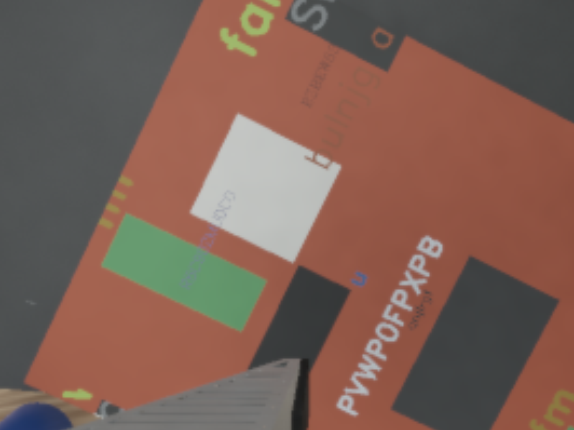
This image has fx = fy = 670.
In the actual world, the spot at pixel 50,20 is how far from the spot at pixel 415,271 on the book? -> 143 mm.
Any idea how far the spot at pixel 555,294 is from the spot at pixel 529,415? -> 42 mm.
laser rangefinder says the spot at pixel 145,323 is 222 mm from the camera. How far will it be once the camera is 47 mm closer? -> 175 mm.
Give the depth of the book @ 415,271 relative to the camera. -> 215 mm.
